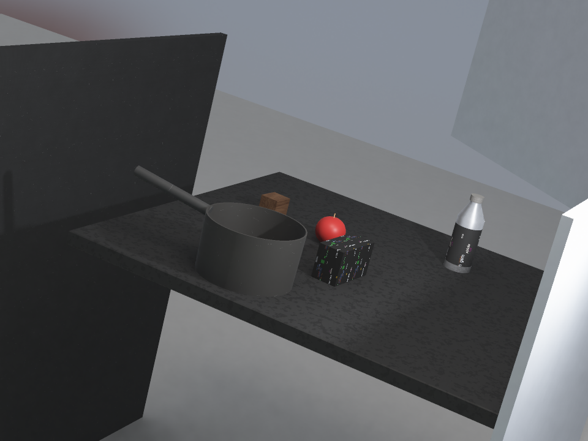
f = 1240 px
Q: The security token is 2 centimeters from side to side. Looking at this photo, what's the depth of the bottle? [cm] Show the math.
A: Physical size ≈ 6.0 cm
Edge pixels: (453, 229), (480, 236)
Size in pixels = sqrt((480 - 453)^2 + (236 - 229)^2) = 28 px
Distance from the camera = focal length * physical size / size in pixels = 1240 * 6.0 / 28 = 265.7 cm
